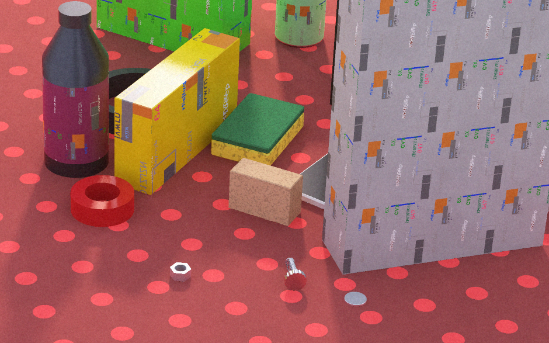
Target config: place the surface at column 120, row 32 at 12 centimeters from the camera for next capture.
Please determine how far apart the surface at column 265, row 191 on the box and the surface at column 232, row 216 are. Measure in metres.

0.04 m.

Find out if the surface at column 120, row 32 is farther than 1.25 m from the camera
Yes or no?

Yes.

